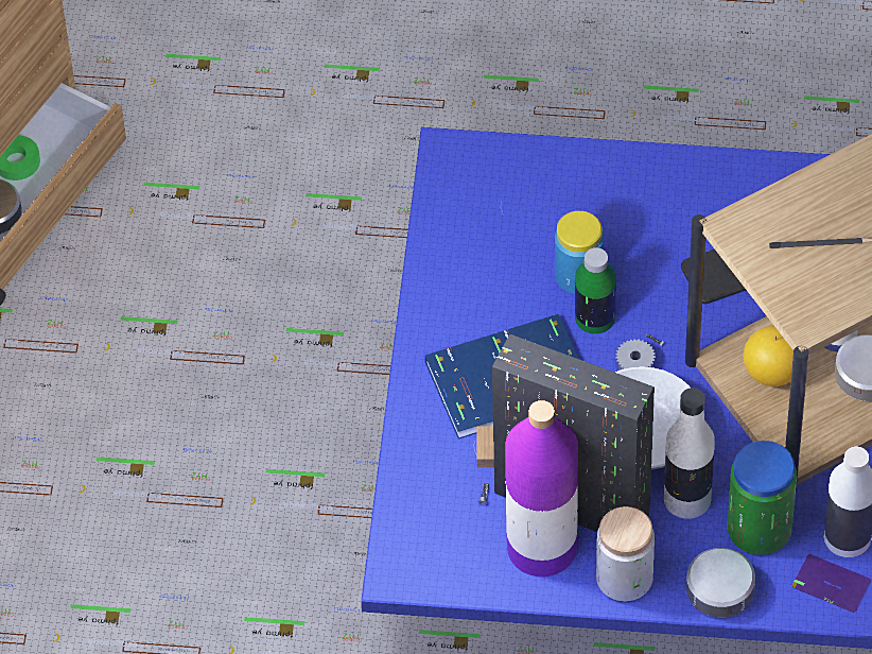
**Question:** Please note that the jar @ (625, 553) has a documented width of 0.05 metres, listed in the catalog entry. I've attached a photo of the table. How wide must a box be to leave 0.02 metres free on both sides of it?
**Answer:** 0.09 metres

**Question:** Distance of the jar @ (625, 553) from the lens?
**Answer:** About 3.66 metres

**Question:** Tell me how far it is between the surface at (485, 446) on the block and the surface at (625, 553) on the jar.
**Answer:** About 0.21 metres

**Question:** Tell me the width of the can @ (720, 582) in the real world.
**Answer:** About 0.06 metres

